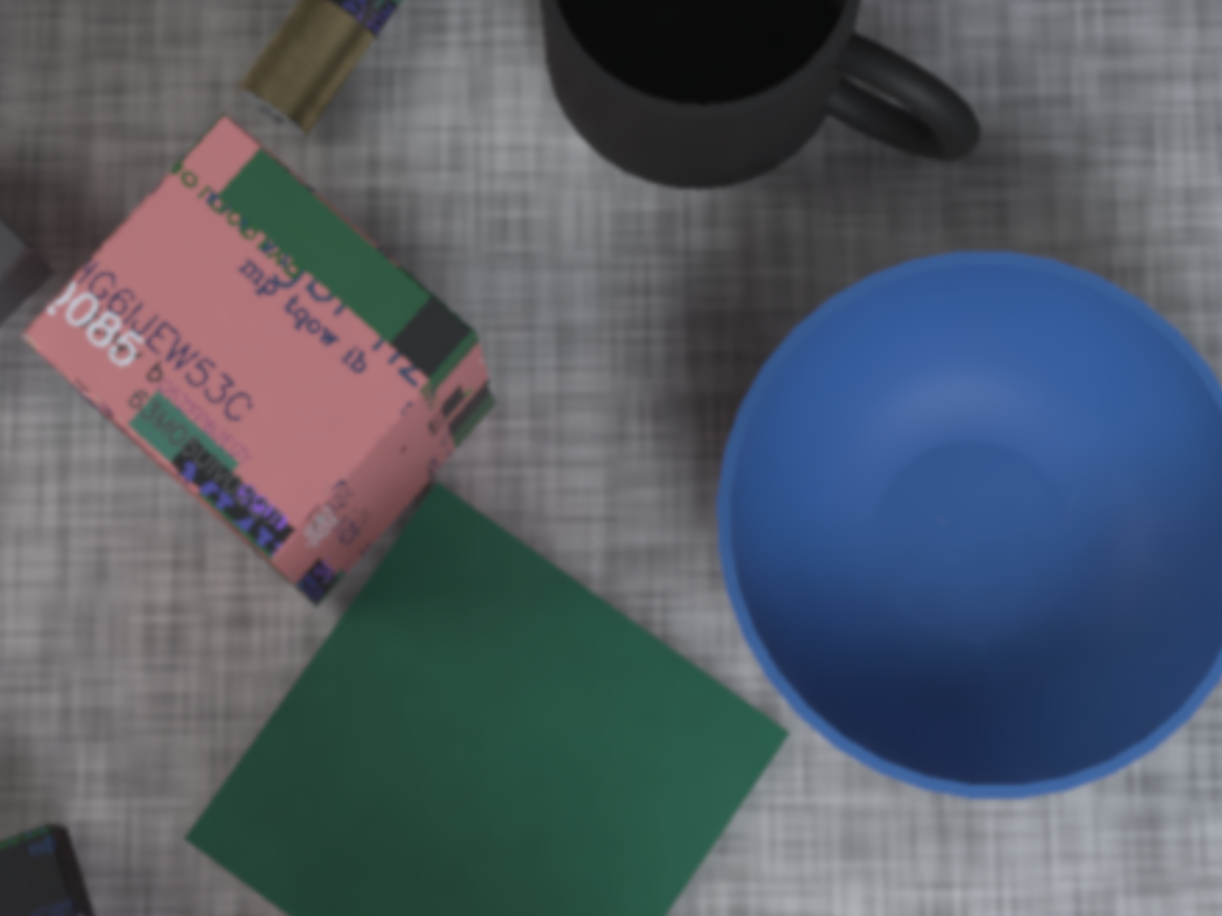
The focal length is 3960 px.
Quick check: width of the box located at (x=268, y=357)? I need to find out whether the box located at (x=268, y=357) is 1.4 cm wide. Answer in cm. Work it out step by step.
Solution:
Depth ≈ 84.6 cm
Edges: (167, 473), (374, 243)
Size in pixels = √((374 − 167)² + (473 − 243)²) = 309 px
Physical size = depth × size in pixels ÷ focal length = 84.6 × 309 ÷ 3960 = 6.6 cm
